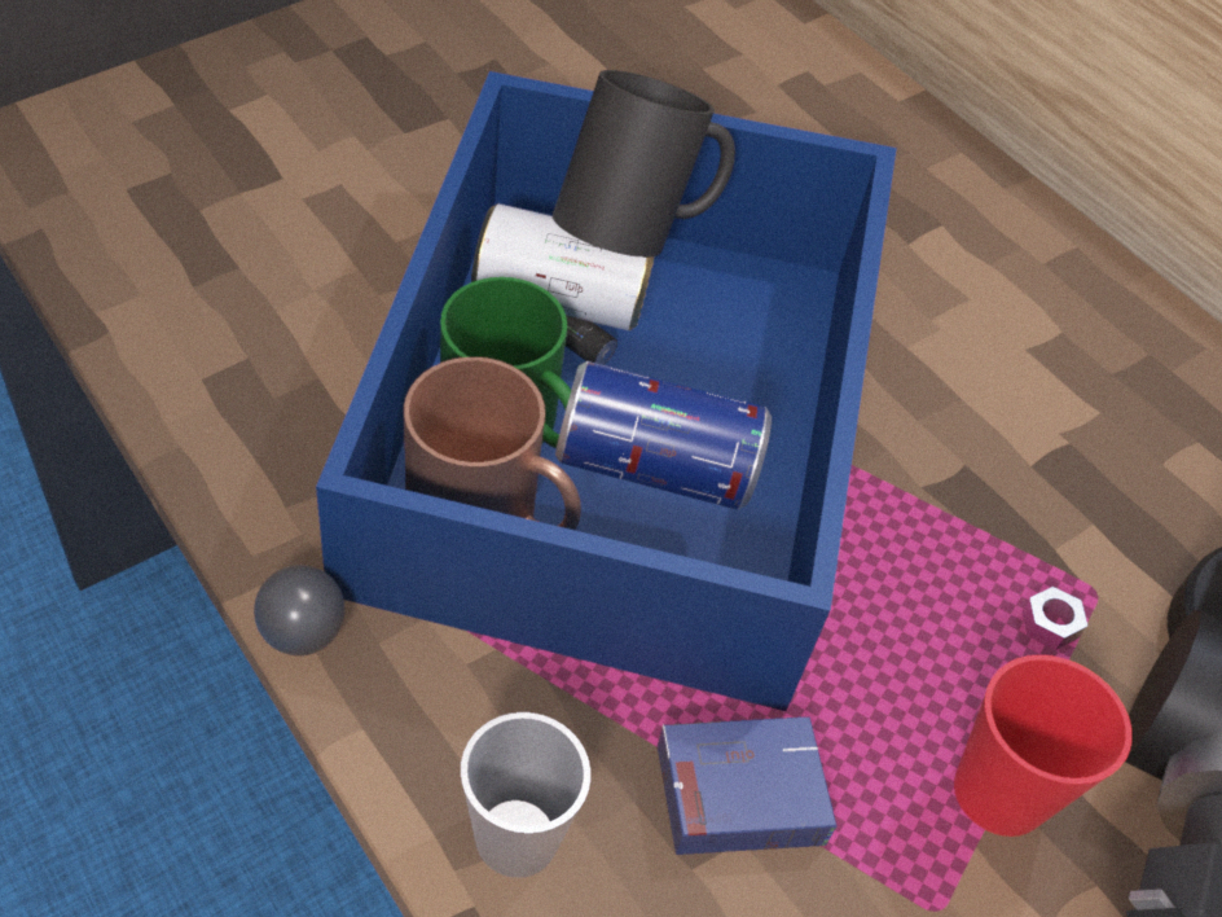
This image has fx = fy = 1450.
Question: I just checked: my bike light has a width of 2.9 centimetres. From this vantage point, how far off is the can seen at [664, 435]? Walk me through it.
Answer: Real size ≈ 6.3 cm
Edges: (651, 486), (677, 385)
Size in pixels = √((677 − 651)² + (486 − 385)²) = 104 px
Depth = focal length × real size / size in pixels = 1450 × 6.3 / 104 = 87.8 cm
